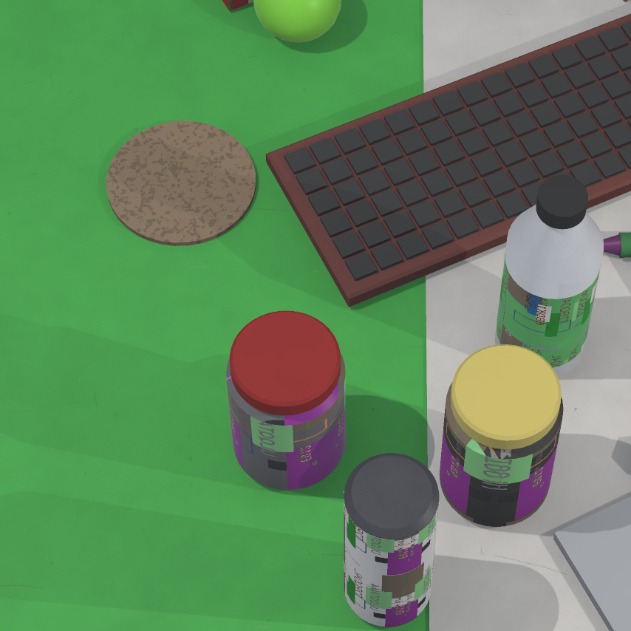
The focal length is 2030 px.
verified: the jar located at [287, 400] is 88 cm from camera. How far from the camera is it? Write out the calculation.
Depth = 88.0 cm (your figure)
There's nothing to calculate: the depth is 88.0 cm.
